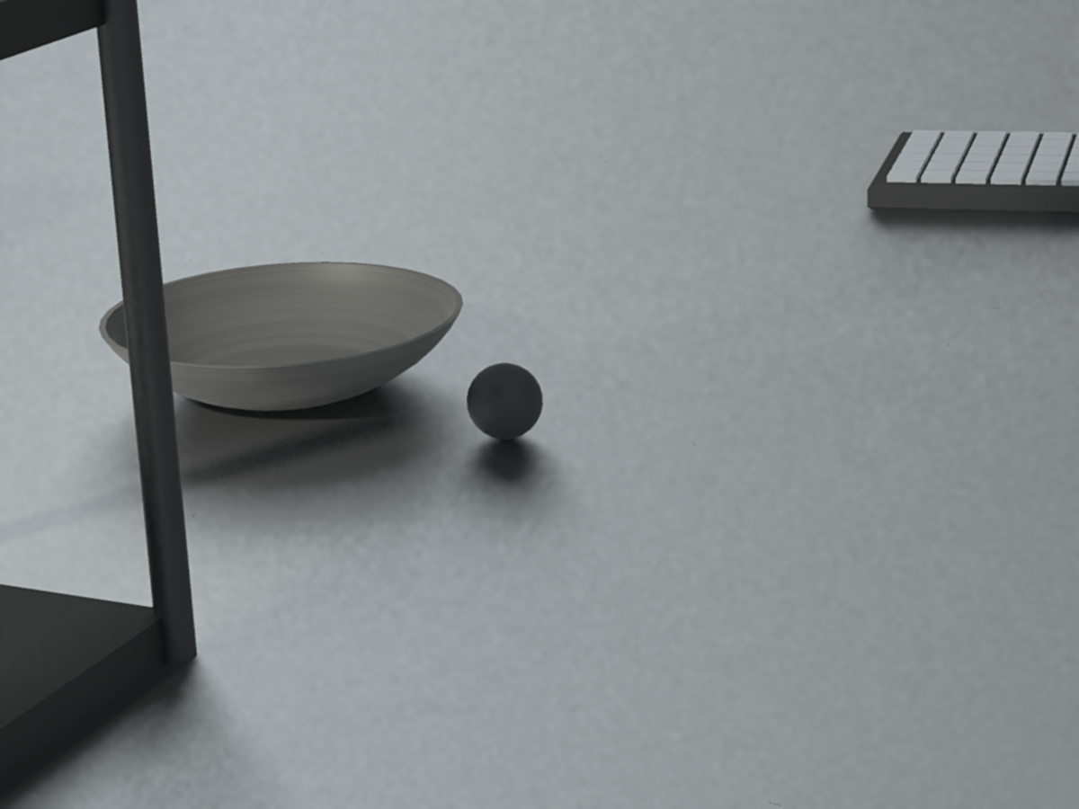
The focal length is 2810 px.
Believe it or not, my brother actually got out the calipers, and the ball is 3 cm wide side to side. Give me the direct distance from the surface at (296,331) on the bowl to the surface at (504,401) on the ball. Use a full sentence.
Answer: Between the surface at (296,331) on the bowl and the surface at (504,401) on the ball, the distance is 17.6 cm.
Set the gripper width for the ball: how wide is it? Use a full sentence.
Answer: The ball measures 3 cm across.
